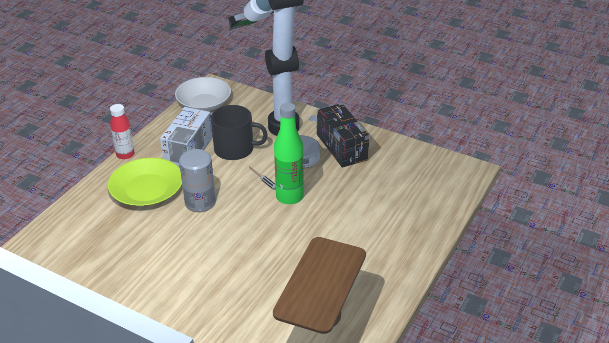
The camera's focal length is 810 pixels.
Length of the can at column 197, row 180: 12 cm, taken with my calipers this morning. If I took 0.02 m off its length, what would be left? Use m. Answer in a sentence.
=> It works out to 0.1 m.
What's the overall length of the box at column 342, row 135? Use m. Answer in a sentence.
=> It's 0.14 m long.
